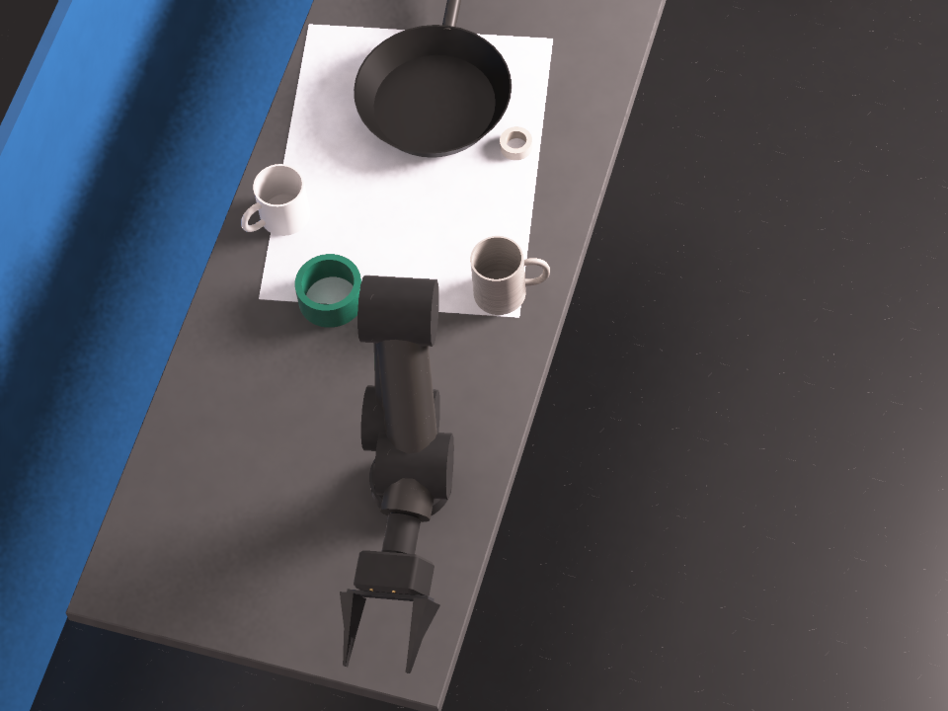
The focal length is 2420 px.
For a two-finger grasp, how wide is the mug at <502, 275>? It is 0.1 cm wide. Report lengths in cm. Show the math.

0.1 cm can't be right, so I'll go by the picture.
Distance ~ 347.7 cm
Endpoints: (475, 247), (524, 296)
Size in the image = sqrt((524 - 475)**2 + (296 - 247)**2) = 69 px
Real size = distance * size in the image / focal length = 347.7 * 69 / 2420 = 9.9 cm
